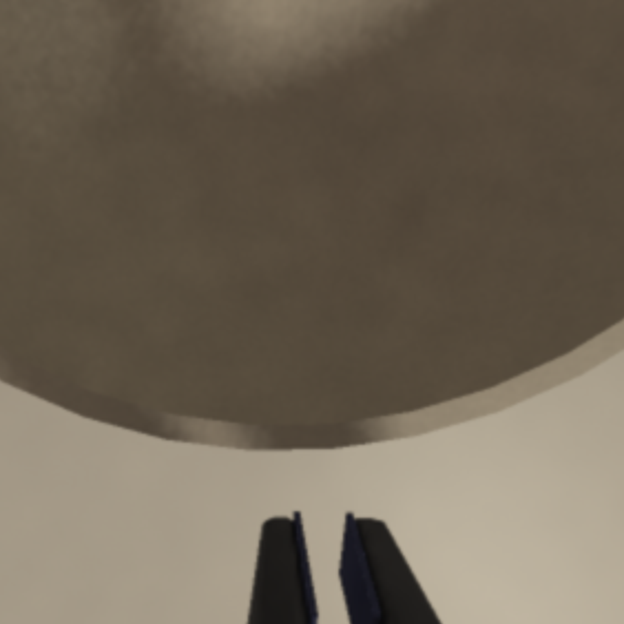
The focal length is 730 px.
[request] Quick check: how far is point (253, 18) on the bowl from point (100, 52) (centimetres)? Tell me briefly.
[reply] roughly 1.6cm
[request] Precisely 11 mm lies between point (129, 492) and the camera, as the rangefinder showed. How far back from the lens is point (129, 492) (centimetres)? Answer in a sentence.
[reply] It looks closer to 10.7cm, so I'd double-check that 11 mm.
